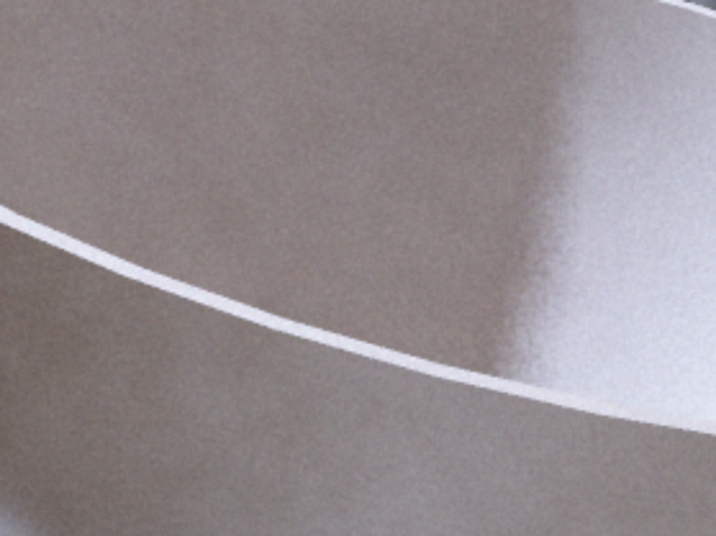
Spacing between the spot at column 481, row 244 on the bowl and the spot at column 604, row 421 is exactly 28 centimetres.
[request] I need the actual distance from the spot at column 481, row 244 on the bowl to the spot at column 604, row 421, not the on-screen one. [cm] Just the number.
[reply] 28
